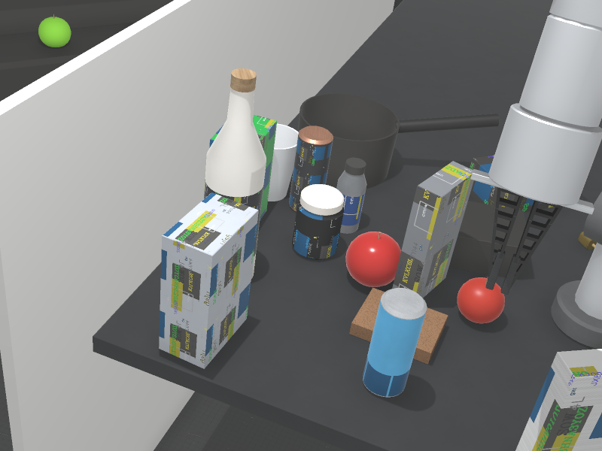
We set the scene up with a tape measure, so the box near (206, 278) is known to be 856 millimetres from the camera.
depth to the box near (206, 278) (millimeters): 856
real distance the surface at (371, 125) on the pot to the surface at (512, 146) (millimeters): 750
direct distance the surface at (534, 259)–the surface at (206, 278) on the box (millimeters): 559
